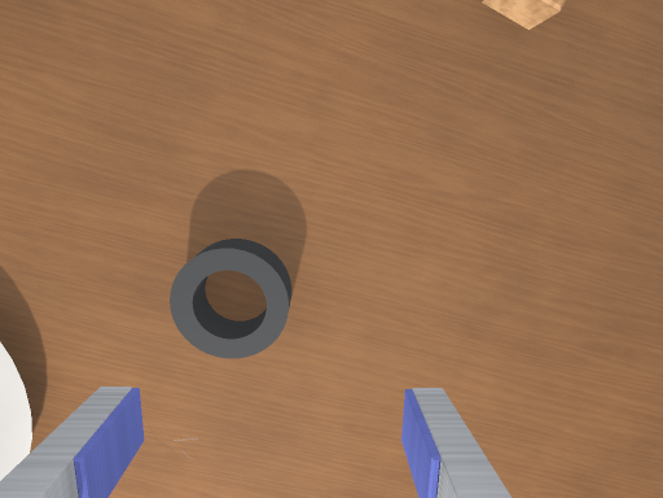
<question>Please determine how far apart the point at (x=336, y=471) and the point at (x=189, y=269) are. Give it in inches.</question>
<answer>About 5.5 in.</answer>
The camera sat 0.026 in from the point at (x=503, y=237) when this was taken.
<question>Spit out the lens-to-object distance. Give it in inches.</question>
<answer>0.026 in can't be right. It looks like about 7.2 in.</answer>
